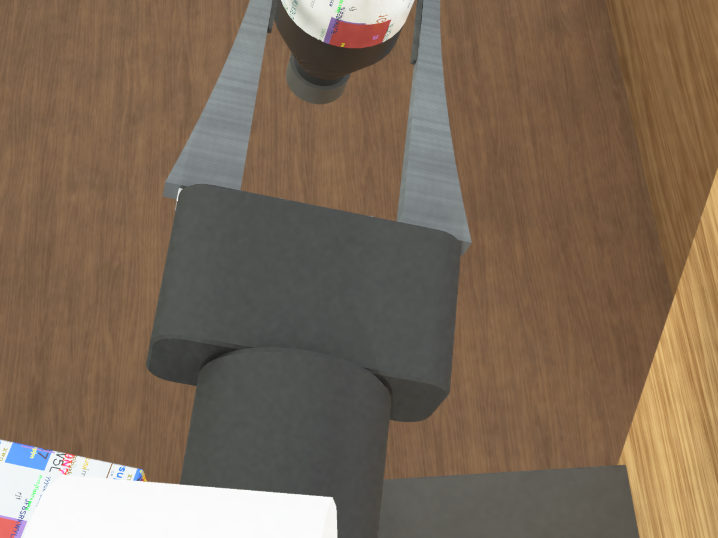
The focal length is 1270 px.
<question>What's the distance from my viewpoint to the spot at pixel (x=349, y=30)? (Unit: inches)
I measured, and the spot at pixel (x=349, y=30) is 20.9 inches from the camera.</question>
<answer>20.9 inches</answer>
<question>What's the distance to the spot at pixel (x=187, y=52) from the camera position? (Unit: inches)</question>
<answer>75.6 inches</answer>
